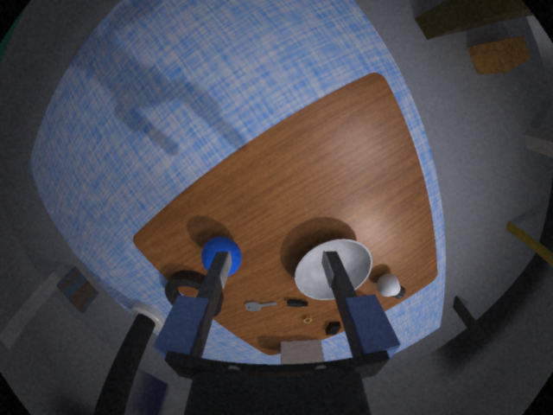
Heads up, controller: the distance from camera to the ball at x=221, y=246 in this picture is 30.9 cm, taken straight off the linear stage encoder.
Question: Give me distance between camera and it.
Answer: 30.9 cm

